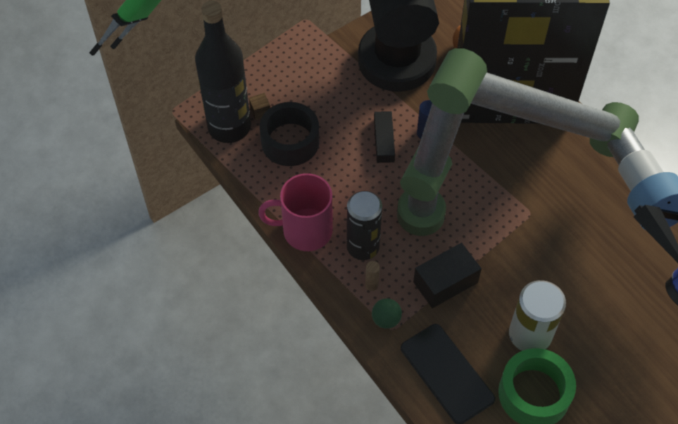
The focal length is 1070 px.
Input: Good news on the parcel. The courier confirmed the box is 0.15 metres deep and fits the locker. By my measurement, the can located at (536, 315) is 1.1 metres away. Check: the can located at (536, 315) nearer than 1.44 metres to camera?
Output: Yep.
